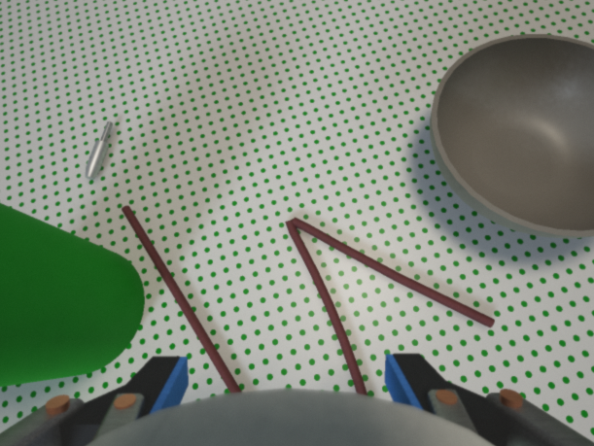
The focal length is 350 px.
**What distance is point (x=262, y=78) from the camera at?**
263 mm

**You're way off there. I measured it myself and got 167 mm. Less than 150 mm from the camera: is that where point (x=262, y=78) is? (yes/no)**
No

